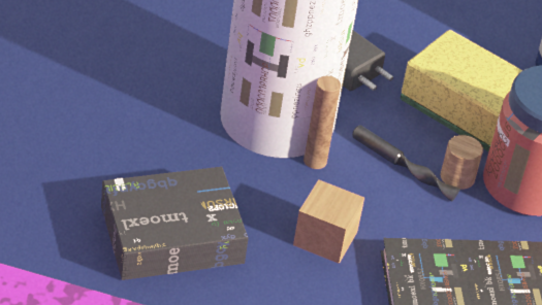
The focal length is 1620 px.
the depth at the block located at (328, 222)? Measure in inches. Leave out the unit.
44
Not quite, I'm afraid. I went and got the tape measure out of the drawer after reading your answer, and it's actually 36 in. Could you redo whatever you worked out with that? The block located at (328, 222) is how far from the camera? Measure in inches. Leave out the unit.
36
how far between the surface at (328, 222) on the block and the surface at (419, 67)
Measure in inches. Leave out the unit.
5.9
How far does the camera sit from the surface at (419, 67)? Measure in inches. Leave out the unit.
40
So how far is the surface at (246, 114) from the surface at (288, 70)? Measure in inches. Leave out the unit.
2
